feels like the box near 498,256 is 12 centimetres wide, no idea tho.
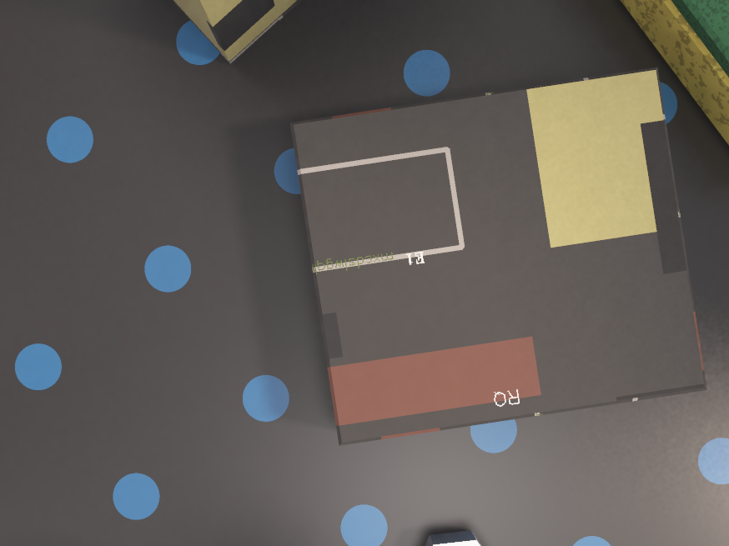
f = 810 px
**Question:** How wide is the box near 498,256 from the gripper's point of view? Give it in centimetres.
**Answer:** I'd say 8.8 centimeters.

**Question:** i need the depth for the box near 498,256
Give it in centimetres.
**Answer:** Roughly 19.2 centimeters from the viewpoint.

